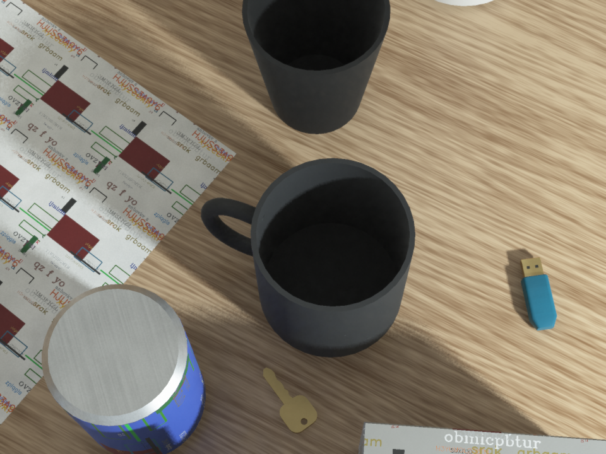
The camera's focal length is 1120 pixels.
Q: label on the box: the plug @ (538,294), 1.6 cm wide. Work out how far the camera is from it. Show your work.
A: Actual size ≈ 1.6 cm (from the question)
Edges: (524, 296), (550, 291)
Size in pixels = √((550 − 524)² + (296 − 291)²) = 26 px
Distance = focal length × actual size ÷ size in pixels = 1120 × 1.6 ÷ 26 = 68.9 cm
